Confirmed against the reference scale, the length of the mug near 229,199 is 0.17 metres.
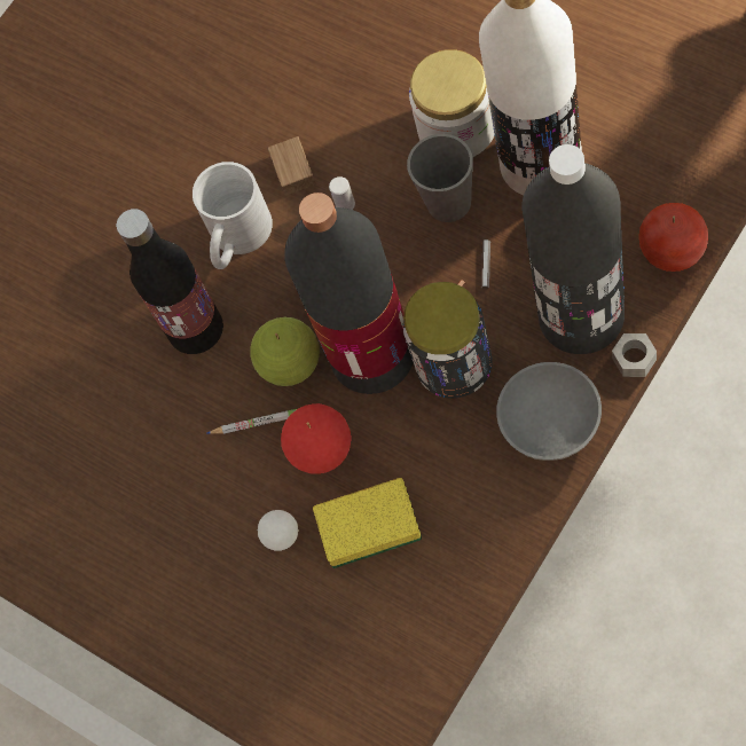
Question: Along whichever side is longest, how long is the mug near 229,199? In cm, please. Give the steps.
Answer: True span = 17.0 cm (given)
No estimate is needed, so the answer is 17.0 cm.
